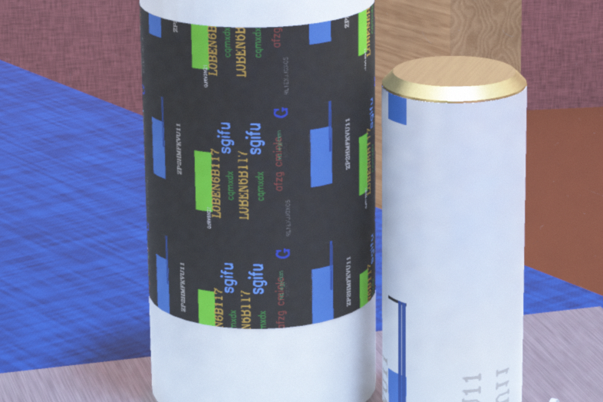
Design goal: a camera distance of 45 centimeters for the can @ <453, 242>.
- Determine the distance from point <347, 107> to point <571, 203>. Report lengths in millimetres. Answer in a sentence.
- The Euclidean distance from point <347, 107> to point <571, 203> measures 2297 mm.
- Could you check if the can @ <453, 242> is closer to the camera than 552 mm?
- No
